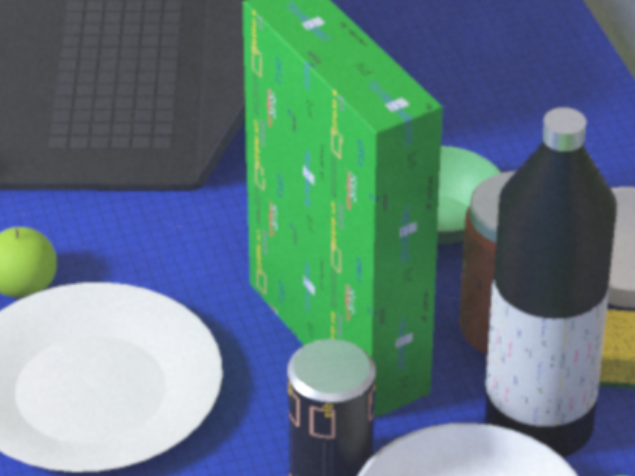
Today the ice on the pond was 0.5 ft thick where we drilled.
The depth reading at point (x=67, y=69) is 7.5 ft.
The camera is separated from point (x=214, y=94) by 7.2 ft.
